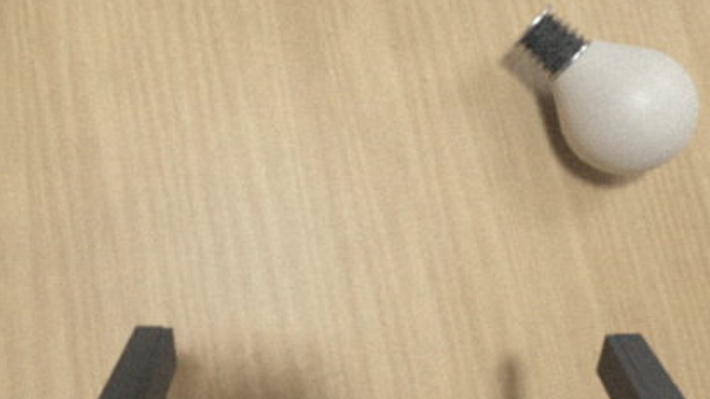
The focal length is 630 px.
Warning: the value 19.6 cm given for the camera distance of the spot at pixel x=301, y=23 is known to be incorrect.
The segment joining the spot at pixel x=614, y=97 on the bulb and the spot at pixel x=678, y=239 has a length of 6.2 cm.
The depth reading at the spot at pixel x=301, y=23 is 20 cm.
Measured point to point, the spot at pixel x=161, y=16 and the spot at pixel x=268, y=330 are 10.1 cm apart.
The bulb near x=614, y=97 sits 17.5 cm from the camera.
